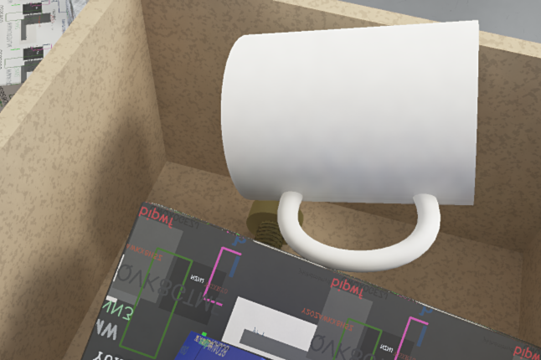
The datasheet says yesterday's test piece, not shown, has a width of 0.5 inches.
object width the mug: 4.4 inches
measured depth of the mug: 10.3 inches
